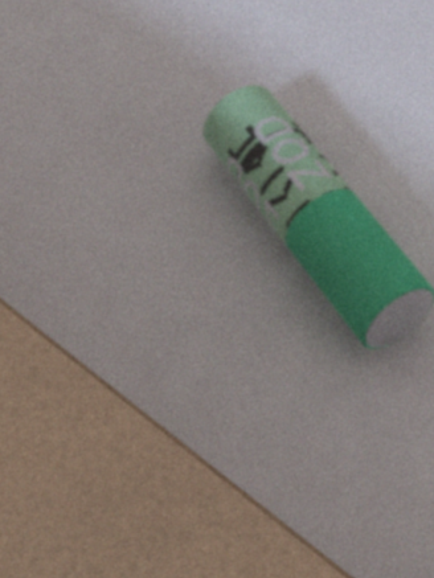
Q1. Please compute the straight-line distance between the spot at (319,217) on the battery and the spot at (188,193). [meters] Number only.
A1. 0.03

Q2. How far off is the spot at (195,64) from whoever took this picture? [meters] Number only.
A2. 0.258

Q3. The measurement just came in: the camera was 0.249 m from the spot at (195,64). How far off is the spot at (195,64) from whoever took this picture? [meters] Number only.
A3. 0.249

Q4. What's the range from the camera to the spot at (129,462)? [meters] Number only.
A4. 0.137

